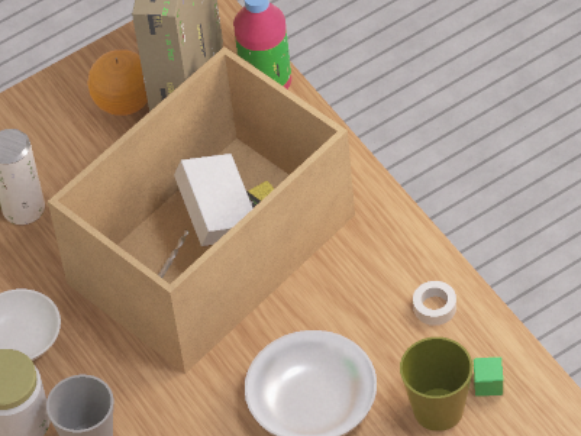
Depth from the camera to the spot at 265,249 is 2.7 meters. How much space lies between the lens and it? 2.7 meters
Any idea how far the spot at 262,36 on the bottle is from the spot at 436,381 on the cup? 0.4 meters
